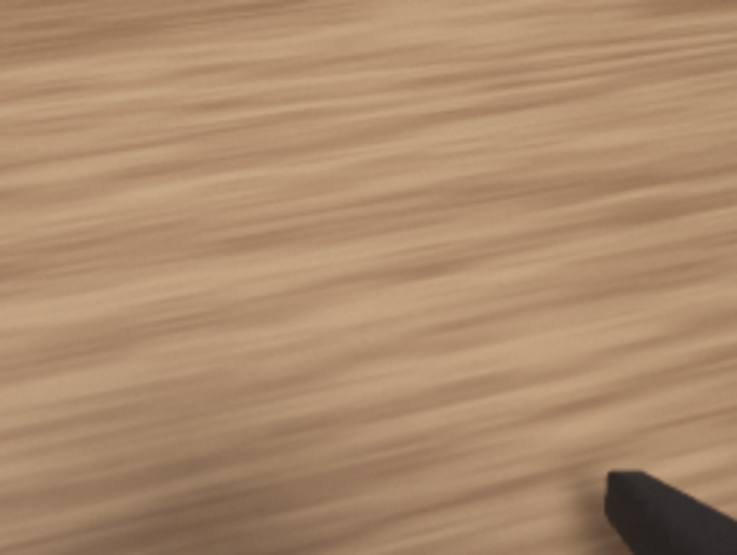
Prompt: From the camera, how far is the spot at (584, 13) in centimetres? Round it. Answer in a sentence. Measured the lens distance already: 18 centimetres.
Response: That's 18 centimetres.

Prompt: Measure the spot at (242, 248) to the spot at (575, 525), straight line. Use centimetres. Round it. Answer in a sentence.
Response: It comes to 7 centimetres.

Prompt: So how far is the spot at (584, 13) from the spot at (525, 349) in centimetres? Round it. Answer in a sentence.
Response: It comes to 9 centimetres.

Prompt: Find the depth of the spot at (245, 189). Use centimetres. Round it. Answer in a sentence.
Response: The camera is 14 centimetres from the spot at (245, 189).

